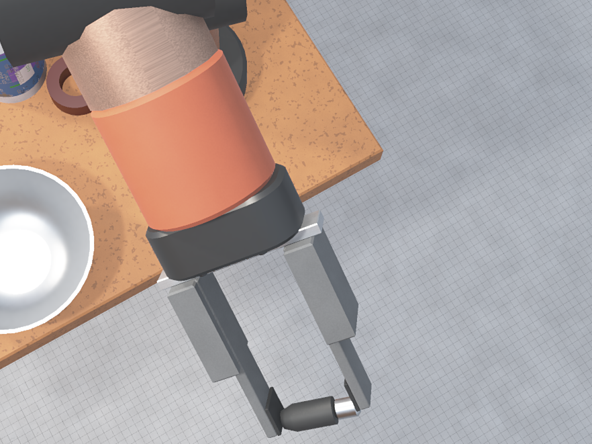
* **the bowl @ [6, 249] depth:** 97.5 cm
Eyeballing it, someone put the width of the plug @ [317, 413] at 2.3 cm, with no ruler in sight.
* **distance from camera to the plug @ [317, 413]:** 59 cm
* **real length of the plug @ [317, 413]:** 4.2 cm
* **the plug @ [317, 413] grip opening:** 1.6 cm
